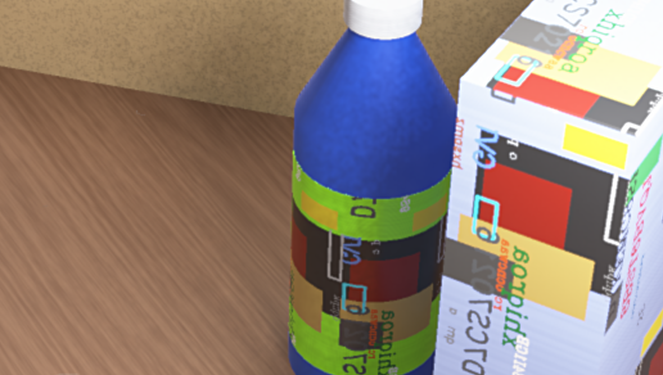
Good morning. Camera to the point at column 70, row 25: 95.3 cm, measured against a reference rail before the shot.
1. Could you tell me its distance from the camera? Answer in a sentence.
The depth of the point at column 70, row 25 is 95.3 cm.
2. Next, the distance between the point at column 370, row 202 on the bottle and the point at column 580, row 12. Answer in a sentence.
The Euclidean distance from the point at column 370, row 202 on the bottle to the point at column 580, row 12 measures 14.4 cm.
